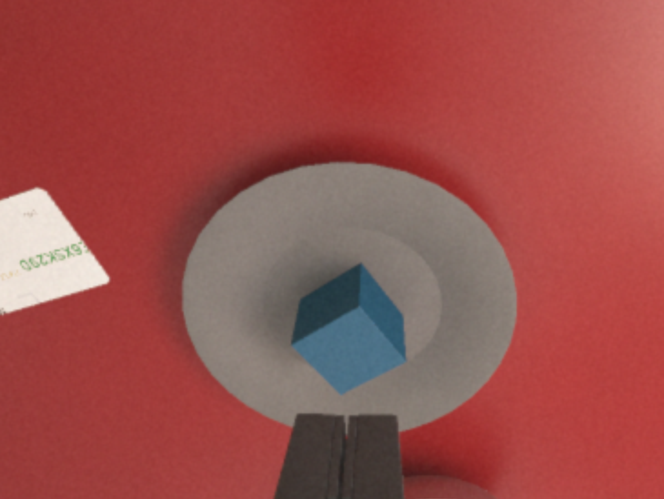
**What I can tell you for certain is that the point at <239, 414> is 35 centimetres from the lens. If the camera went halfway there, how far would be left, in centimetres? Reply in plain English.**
It works out to 17.5cm.

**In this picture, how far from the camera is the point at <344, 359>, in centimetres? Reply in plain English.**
The distance from the camera to the point at <344, 359> is 26.3cm.

